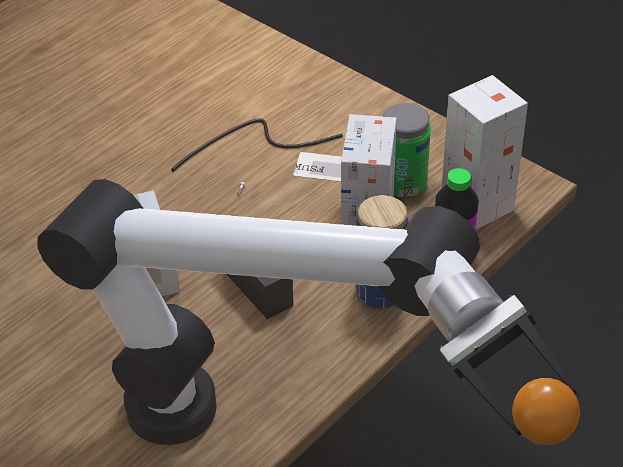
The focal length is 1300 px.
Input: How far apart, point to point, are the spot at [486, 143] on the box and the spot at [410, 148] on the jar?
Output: Approximately 0.13 m.
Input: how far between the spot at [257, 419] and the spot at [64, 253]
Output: About 0.34 m.
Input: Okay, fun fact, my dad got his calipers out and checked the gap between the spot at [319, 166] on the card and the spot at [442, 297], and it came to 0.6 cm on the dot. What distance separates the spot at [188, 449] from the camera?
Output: I'd estimate 1.57 m.
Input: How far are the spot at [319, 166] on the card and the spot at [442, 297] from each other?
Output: 0.6 cm can't be right. It looks like about 0.6 m.
